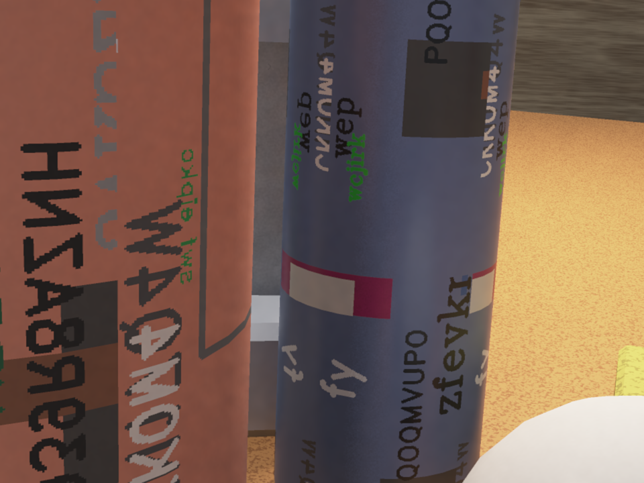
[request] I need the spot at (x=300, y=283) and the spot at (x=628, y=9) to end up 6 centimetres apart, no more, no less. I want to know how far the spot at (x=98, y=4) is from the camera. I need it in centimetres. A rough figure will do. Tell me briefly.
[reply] About 12 centimetres from the camera.
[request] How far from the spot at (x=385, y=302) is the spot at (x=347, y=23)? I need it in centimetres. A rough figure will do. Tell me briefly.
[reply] Around 6 centimetres, point to point.
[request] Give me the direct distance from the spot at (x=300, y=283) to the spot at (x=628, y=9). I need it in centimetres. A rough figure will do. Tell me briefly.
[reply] Roughly 247 centimetres.
